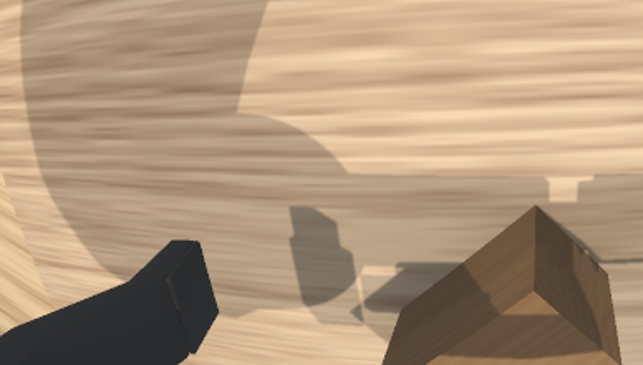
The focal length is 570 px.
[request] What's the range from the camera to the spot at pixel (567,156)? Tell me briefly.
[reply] Around 12.6 cm.
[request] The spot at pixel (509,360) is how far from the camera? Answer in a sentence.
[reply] I'd say 11.3 cm.
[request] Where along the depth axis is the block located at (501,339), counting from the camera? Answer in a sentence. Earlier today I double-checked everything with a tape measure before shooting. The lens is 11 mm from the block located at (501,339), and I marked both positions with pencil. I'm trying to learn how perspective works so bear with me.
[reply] That 11 mm doesn't fit this picture. I'd estimate 11.1 cm.
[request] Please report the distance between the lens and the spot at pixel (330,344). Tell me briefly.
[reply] 17.8 cm or so.
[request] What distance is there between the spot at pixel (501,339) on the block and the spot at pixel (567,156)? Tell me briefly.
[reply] Straight line: 4.7 cm.
